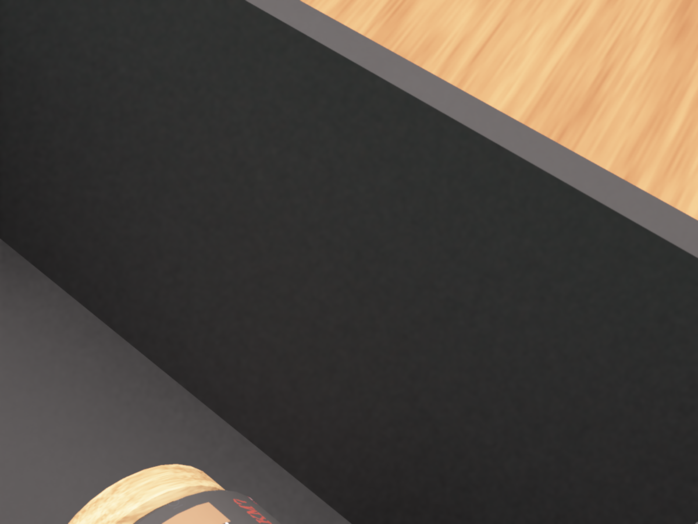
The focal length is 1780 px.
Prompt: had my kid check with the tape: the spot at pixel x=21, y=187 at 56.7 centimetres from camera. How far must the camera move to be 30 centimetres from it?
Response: 26.7 centimetres

